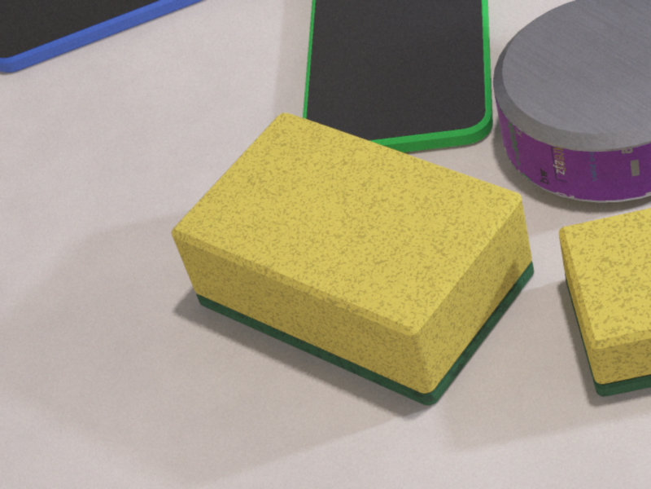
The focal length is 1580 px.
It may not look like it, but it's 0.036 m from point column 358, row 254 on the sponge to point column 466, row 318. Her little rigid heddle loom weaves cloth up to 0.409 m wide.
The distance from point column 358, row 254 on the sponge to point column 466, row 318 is 0.036 m.
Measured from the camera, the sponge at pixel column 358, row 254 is 0.454 m away.
